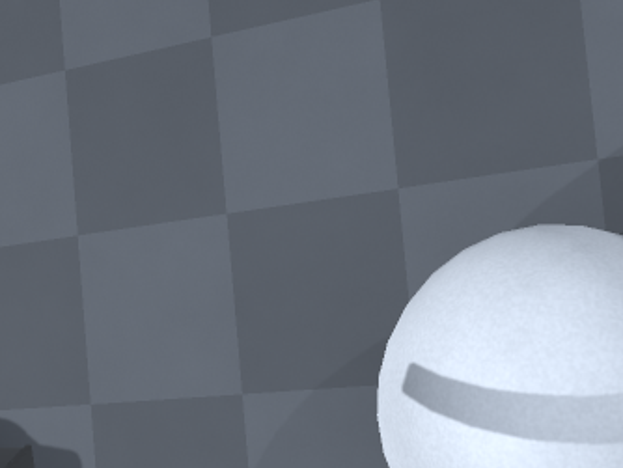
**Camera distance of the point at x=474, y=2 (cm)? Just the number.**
19.5

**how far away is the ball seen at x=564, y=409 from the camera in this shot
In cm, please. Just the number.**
11.8

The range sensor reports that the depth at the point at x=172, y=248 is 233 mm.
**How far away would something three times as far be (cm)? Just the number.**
69.9

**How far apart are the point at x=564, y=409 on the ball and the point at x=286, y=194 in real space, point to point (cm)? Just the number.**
11.4

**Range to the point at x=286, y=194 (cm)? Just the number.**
22

